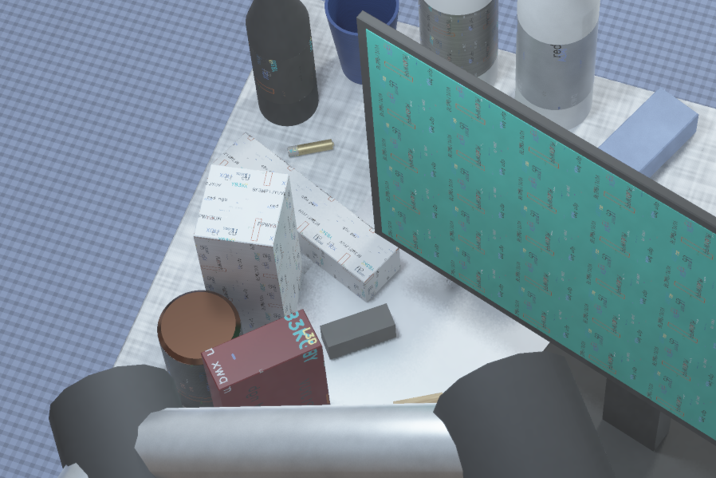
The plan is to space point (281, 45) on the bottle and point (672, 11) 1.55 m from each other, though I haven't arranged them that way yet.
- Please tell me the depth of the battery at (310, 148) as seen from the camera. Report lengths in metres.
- 2.15 m.
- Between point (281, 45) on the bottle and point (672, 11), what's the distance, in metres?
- 1.23 m.
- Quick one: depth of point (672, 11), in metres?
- 3.16 m.
